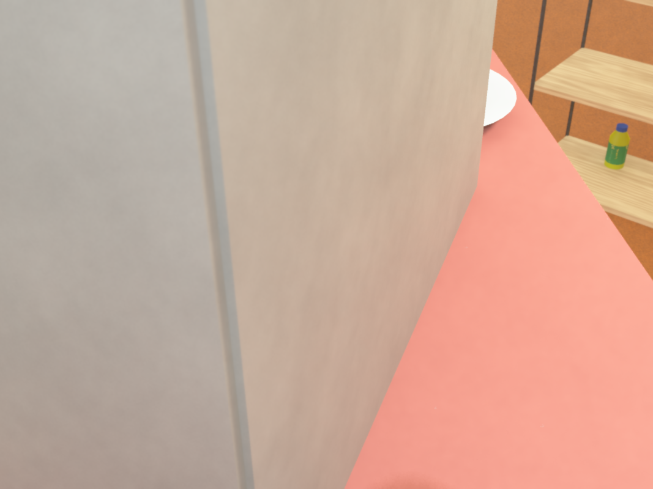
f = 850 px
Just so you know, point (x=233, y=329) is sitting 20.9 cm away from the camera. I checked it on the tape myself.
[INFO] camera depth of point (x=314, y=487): 31 cm
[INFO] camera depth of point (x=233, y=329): 20.9 cm
